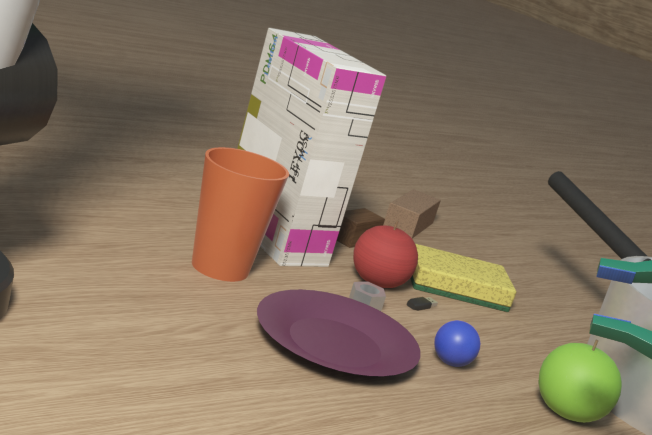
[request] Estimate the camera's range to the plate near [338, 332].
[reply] The camera is 876 mm from the plate near [338, 332].
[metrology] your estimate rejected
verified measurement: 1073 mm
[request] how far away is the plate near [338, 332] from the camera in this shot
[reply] It's 1073 mm away.
